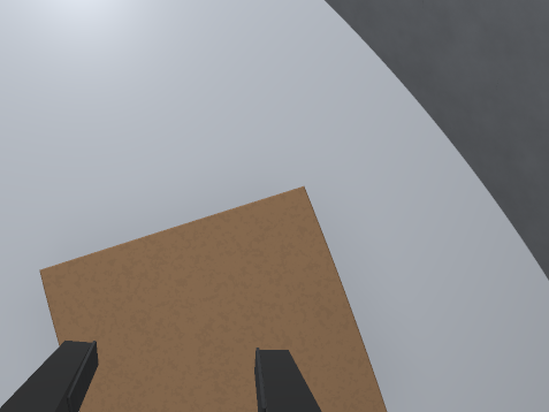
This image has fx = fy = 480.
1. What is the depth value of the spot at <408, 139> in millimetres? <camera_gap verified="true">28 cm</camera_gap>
280
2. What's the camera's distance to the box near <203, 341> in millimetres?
206
